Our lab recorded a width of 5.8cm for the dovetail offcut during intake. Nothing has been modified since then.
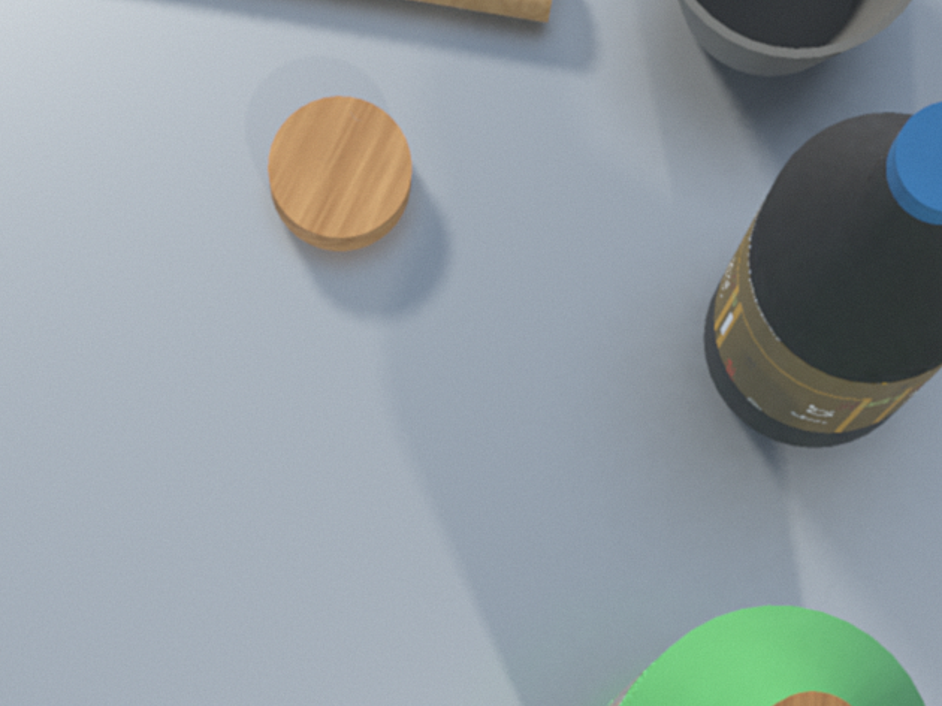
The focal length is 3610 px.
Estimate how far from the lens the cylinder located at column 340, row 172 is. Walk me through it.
Real size ≈ 4.8 cm
Edges: (268, 173), (410, 173)
Size in the image = 410 − 268 = 142 px
Depth = focal length × real size / size in the image = 3610 × 4.8 / 142 = 122.0 cm
